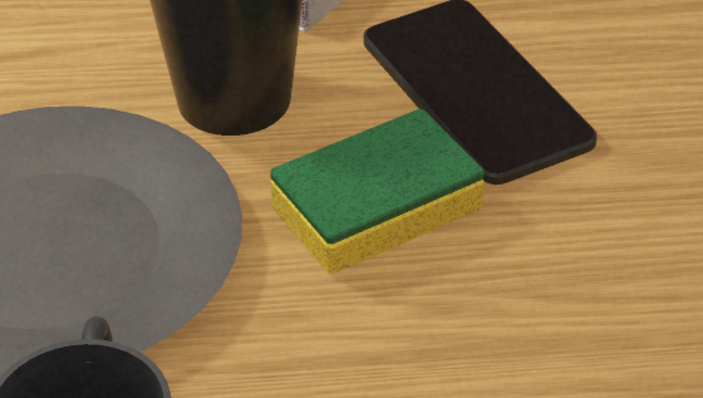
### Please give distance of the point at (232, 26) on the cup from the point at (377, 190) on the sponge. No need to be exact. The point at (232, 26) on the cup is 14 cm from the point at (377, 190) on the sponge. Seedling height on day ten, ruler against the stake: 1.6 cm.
14 cm

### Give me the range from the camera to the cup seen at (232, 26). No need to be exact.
117 cm

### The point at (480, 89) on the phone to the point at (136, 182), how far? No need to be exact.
25 cm

